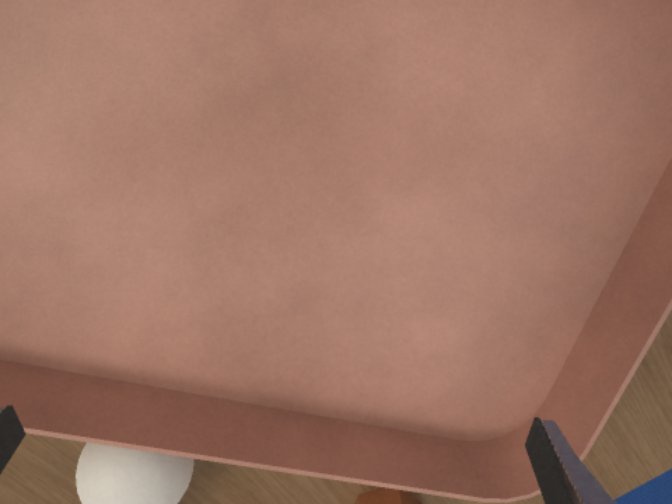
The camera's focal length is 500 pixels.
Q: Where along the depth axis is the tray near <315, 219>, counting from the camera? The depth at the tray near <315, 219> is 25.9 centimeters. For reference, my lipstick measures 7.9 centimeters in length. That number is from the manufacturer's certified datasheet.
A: No need to estimate: it's 25.9 centimeters.
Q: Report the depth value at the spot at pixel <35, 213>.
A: The camera is 24.8 centimeters from the spot at pixel <35, 213>.
